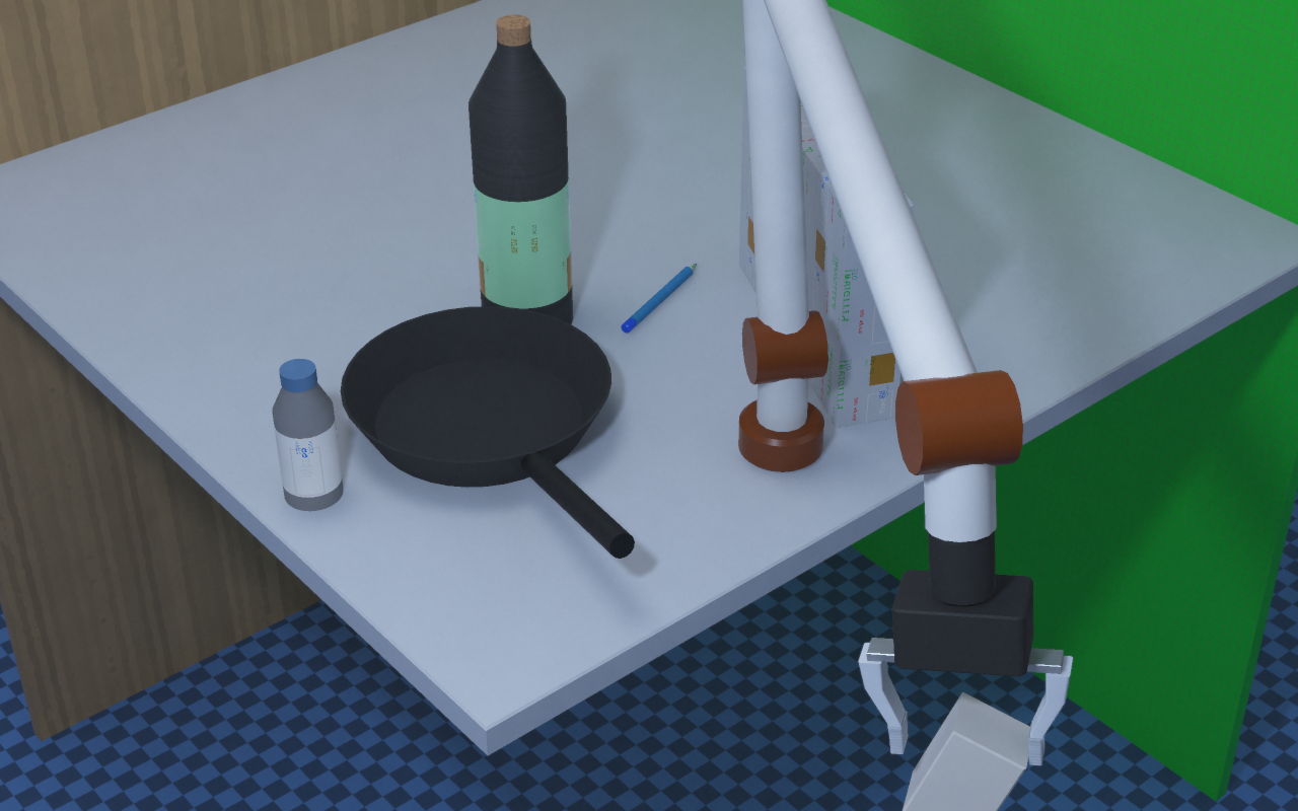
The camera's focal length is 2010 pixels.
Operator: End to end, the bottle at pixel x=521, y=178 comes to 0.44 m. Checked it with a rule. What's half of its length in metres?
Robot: Going by the figure you gave, it's 0.22 m.
